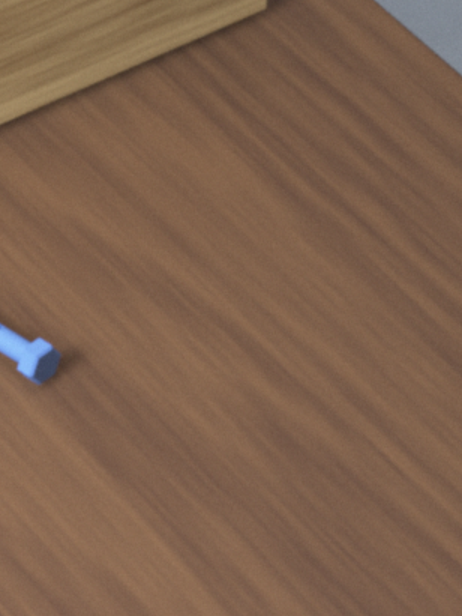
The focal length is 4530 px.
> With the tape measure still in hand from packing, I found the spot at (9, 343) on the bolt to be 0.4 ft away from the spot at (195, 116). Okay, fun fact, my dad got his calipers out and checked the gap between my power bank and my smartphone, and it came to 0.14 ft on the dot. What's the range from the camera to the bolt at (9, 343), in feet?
4.2
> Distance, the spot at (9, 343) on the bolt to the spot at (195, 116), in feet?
0.4
